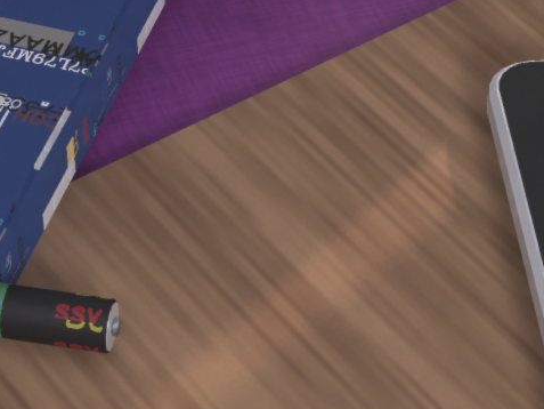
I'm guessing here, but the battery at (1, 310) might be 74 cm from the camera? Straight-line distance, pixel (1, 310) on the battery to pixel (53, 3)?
around 8 cm

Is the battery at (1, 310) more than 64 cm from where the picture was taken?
nope

